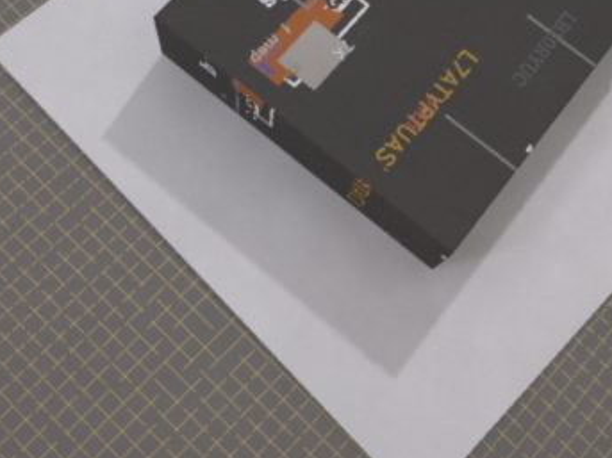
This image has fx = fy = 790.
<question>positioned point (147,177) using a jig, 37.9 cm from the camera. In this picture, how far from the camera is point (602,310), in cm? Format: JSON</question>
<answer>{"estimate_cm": 38.2}</answer>
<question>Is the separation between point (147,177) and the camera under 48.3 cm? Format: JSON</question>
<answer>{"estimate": true}</answer>
